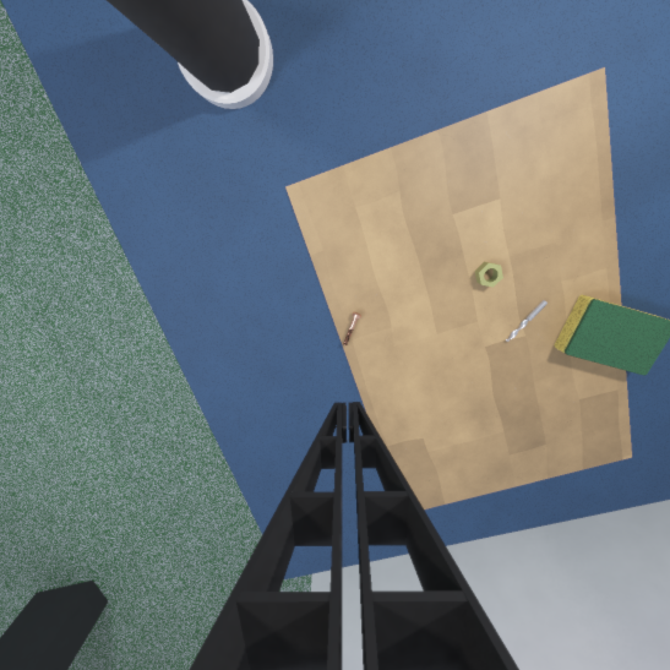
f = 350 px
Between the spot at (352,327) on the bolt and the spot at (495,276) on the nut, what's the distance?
7.1 in
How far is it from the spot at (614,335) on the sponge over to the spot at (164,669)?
98.1 in
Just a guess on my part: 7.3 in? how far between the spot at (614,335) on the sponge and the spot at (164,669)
98.1 in
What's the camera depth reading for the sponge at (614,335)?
16 in
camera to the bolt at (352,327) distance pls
16.8 in
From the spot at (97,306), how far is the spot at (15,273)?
10.2 in
